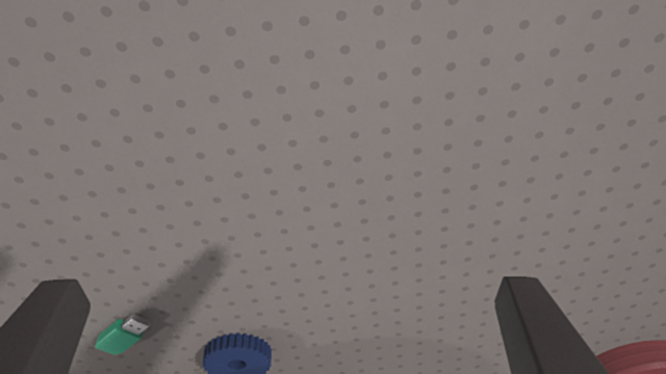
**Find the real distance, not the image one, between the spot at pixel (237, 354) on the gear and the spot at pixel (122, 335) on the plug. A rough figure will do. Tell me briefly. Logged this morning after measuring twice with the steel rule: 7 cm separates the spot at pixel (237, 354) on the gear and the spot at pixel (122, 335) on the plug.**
Based on your figure, 7 cm.

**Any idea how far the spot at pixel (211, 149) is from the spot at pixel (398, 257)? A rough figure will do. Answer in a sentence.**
It comes to 12 cm.

